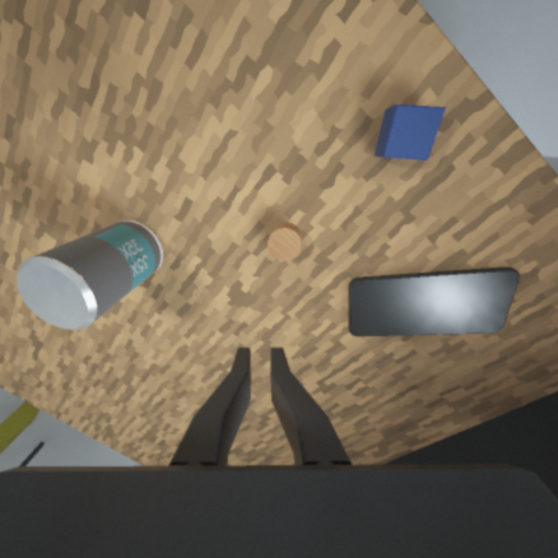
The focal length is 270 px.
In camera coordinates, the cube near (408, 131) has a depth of 213 mm.
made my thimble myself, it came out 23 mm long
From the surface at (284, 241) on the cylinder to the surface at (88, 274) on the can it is 169 mm.
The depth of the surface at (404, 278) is 287 mm.
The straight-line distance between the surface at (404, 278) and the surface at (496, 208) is 94 mm.
